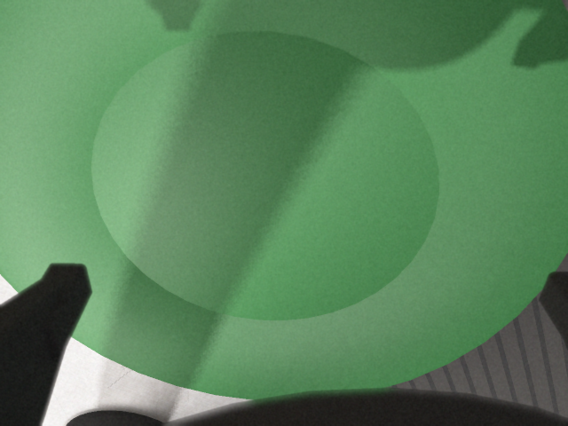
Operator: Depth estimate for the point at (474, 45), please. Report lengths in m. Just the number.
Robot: 0.162
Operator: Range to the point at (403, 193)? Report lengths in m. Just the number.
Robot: 0.206
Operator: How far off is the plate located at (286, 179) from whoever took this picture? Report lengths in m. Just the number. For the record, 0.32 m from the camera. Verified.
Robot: 0.32
